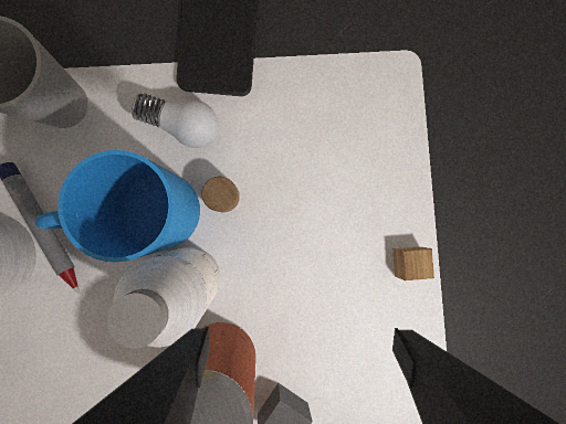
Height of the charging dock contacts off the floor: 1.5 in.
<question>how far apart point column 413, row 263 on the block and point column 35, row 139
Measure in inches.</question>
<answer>14.6 in</answer>
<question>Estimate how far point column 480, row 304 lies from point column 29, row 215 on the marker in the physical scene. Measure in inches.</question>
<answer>17.2 in</answer>
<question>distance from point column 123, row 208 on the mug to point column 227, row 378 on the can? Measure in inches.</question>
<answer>7.6 in</answer>
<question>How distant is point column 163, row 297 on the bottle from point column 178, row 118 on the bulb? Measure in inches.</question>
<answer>6.5 in</answer>
